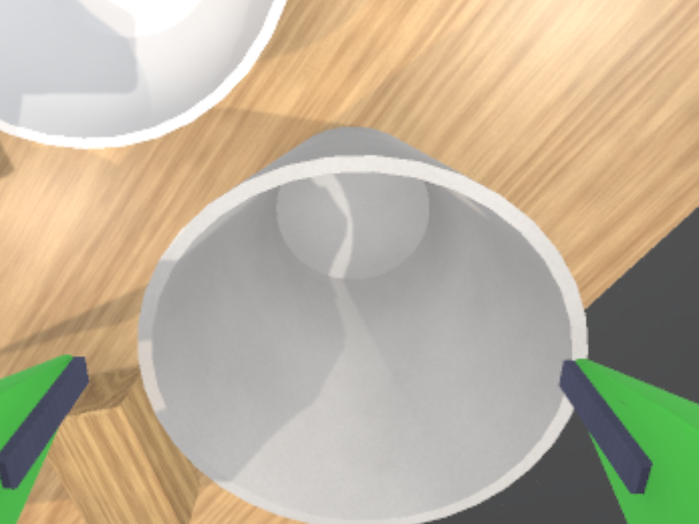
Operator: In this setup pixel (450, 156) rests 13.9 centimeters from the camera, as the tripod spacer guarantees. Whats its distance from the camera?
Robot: 13.9 centimeters.
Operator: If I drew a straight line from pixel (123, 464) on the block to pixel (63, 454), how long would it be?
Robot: ~2 centimeters.
